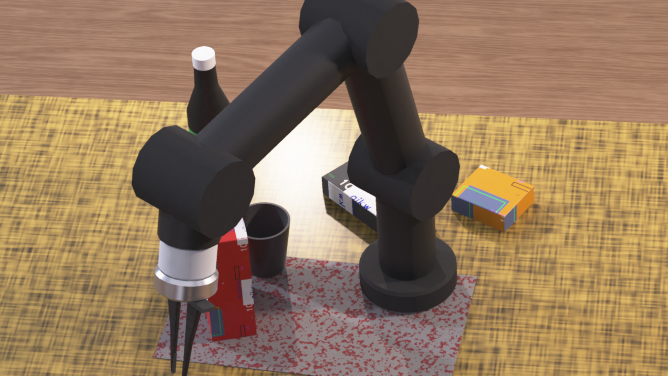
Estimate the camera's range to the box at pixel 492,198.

That's 3.67 meters.

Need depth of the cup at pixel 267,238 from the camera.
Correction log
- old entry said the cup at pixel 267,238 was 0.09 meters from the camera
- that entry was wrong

It's about 3.55 meters away.

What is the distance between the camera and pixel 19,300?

Estimated at 3.6 meters.

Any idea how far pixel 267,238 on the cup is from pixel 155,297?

That's roughly 0.17 meters.

